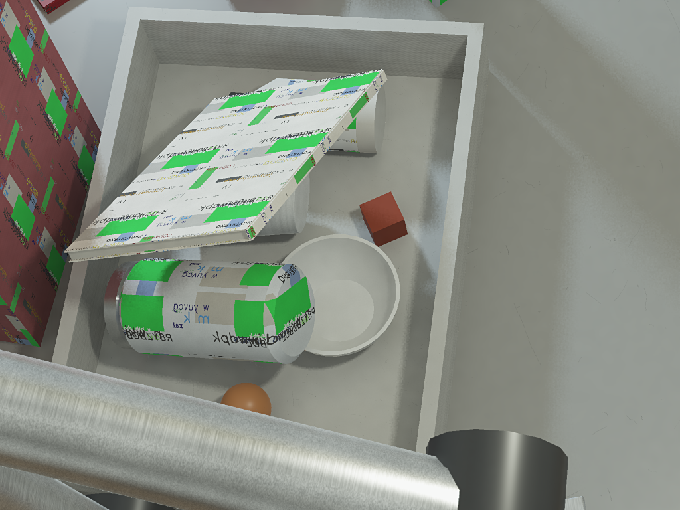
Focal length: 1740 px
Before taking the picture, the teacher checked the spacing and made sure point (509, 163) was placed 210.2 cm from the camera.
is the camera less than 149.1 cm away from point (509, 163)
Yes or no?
no

